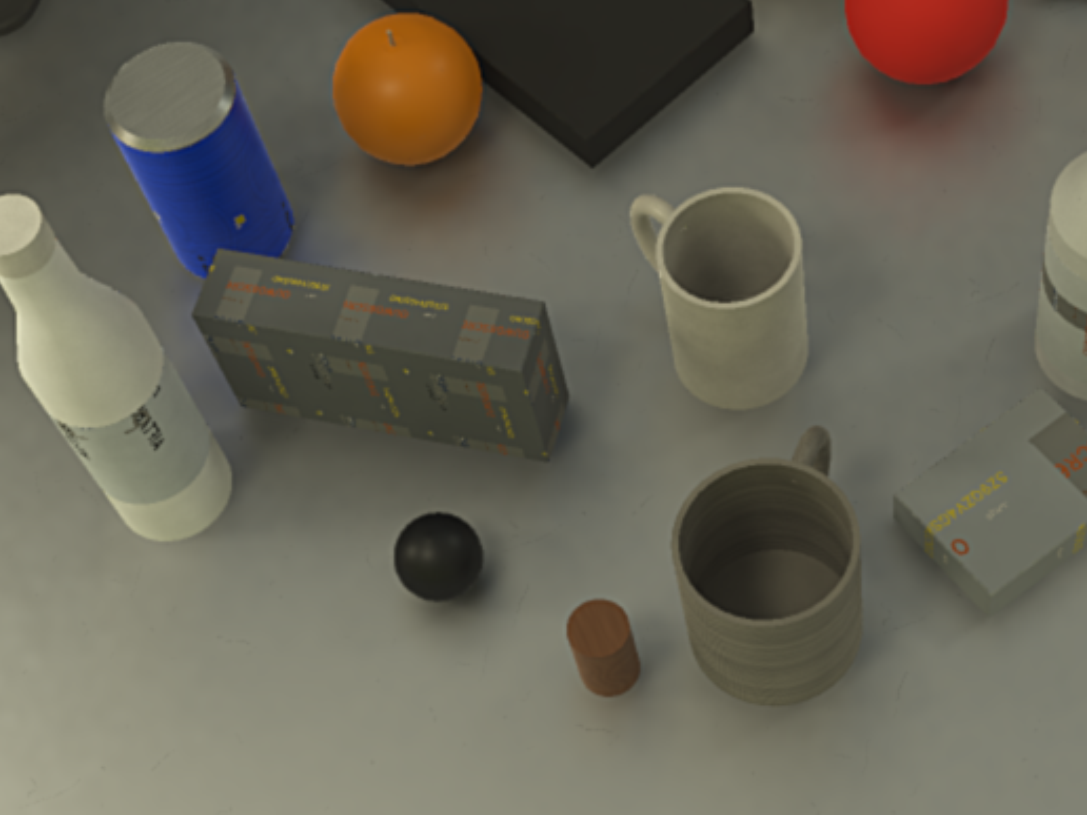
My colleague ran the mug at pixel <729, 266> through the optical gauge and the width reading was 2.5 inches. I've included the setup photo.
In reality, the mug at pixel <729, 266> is 2.5 inches wide.
